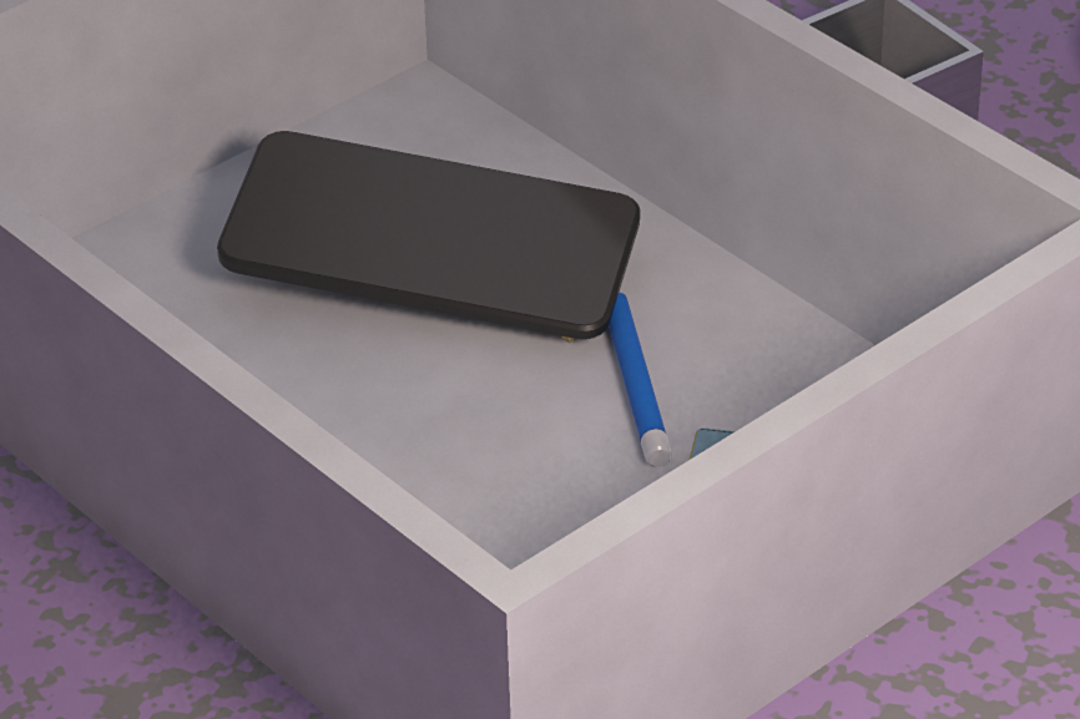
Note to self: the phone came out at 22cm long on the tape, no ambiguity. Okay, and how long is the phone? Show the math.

Actual span ≈ 22.0 cm (as stated)
So the length is 22.0 cm.
